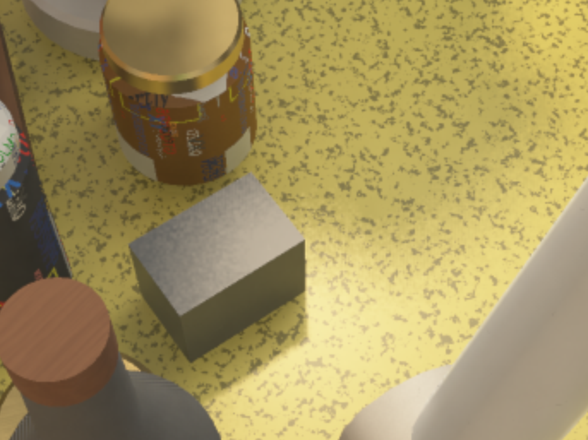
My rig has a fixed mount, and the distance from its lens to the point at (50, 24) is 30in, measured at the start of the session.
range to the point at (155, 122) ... 26.5in.
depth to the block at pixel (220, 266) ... 25.3in.
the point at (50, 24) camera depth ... 30in.
